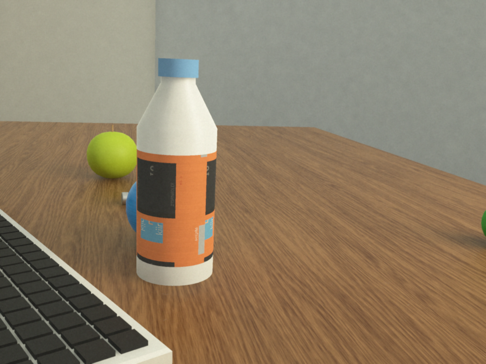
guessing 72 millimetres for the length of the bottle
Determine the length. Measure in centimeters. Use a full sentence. The overall length of the bottle works out to 16.8 cm.
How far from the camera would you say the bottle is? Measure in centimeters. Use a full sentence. Along the camera's viewing axis, the bottle is 38.5 cm out.
